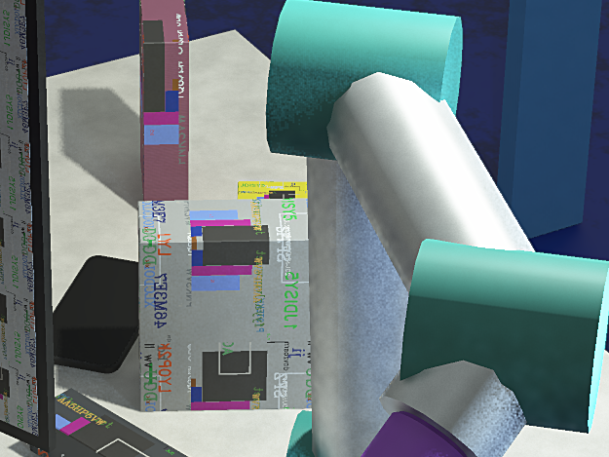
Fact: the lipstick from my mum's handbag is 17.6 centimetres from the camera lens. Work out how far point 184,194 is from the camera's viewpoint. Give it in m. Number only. 2.58
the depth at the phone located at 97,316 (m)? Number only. 2.44
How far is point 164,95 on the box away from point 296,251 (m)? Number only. 0.31
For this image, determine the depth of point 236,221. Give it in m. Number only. 2.29
